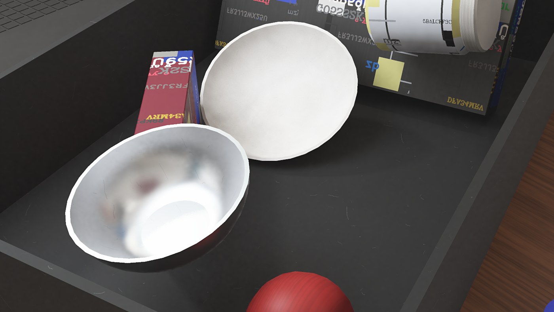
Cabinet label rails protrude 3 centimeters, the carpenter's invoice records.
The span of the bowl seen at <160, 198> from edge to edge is 13 centimeters.
